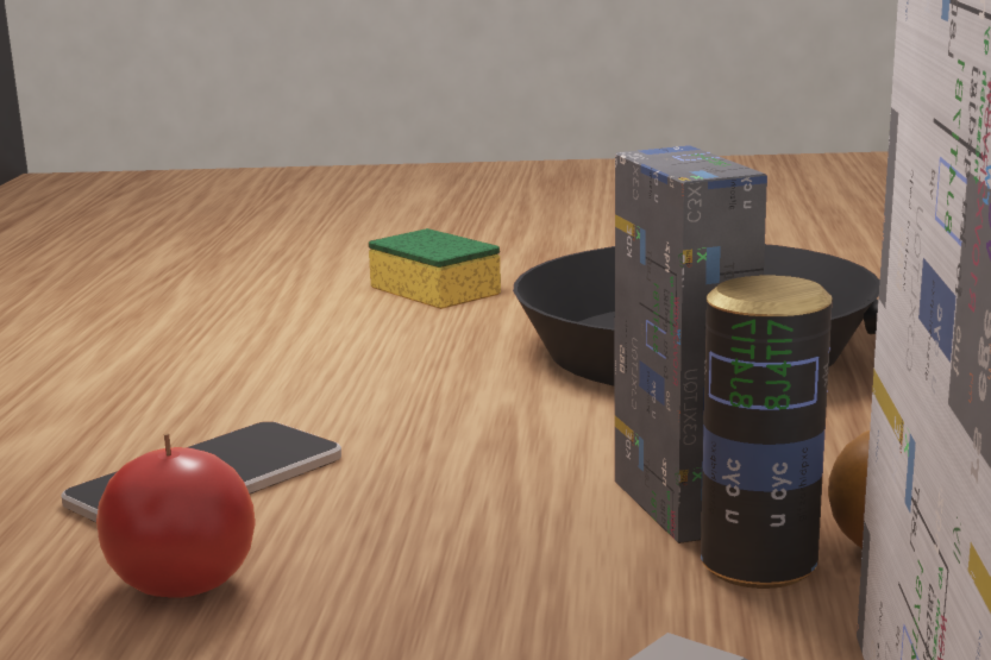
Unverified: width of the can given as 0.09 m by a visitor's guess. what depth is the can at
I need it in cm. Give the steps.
True span ≈ 5.1 cm
Edge pixels: (703, 429), (823, 434)
Span in the image = √((823 − 703)² + (434 − 429)²) = 120 px
Focal length ≈ 1530 px
Depth = focal length × true span / span in the image = 1530 × 5.1 / 120 = 65.0 cm
